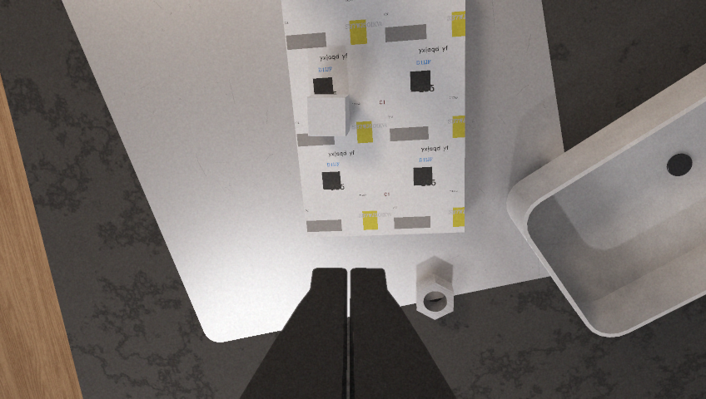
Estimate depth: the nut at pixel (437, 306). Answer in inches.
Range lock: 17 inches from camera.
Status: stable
17 inches
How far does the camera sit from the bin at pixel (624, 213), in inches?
approx. 15.6 inches
